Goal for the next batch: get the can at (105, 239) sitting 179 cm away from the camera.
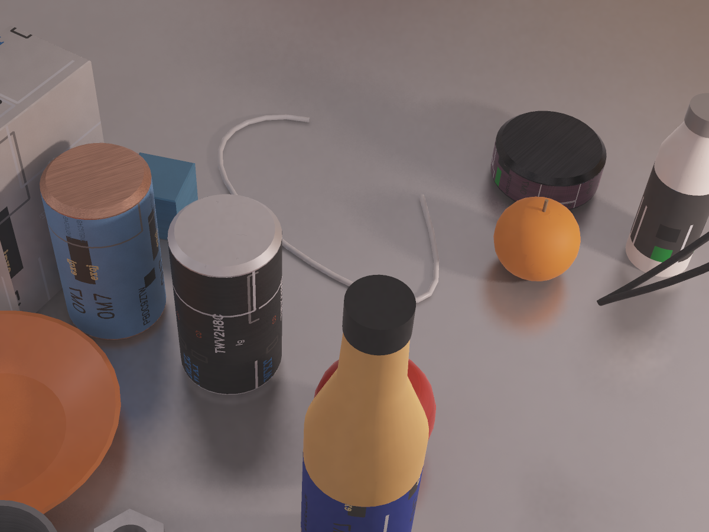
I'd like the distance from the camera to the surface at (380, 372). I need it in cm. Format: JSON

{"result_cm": 45.5}

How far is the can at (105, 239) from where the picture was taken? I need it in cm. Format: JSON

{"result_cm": 63.7}

